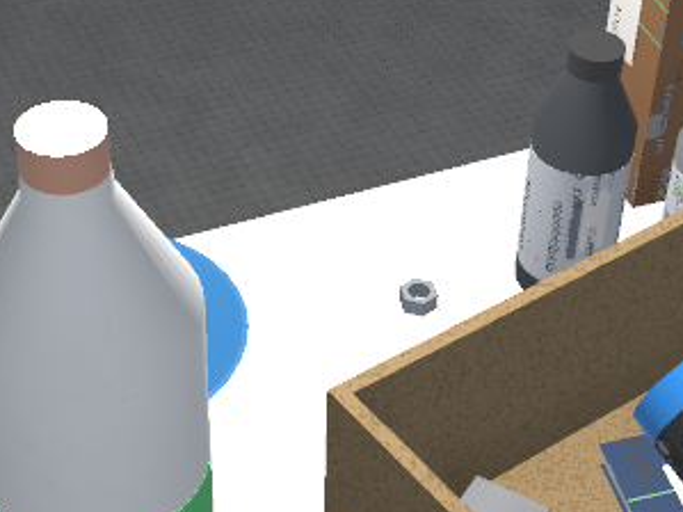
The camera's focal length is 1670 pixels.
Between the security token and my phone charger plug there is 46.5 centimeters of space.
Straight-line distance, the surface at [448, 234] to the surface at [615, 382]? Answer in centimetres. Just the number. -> 16.9
